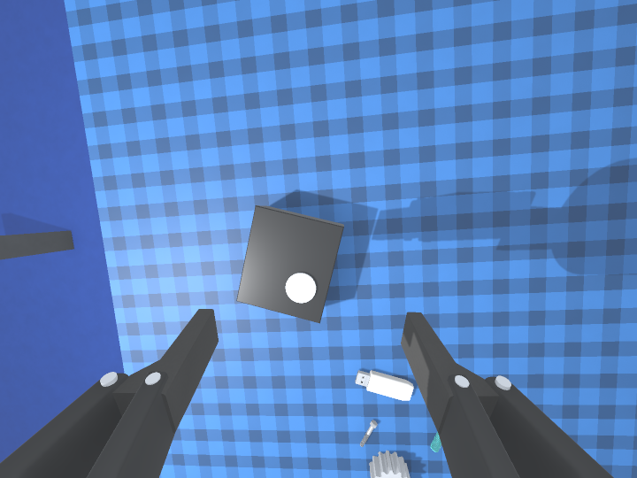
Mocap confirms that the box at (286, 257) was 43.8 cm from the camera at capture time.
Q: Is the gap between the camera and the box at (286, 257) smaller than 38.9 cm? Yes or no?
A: No
